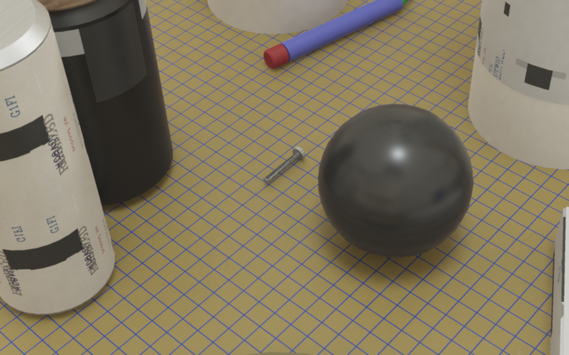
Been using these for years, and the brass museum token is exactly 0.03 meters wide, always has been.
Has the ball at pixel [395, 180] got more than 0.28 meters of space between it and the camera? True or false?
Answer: True.
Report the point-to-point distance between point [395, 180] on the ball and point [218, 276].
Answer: 0.09 meters.
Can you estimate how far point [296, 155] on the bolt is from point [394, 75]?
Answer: 0.09 meters.
